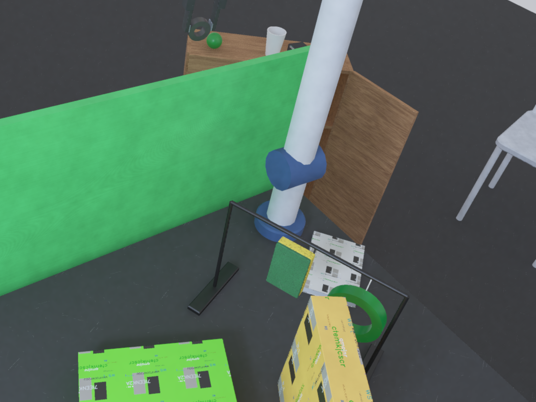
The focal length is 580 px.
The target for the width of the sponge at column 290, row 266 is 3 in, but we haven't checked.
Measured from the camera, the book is 52.6 in away.
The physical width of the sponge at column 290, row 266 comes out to 2.9 in.
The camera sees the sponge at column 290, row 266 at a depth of 41.9 in.
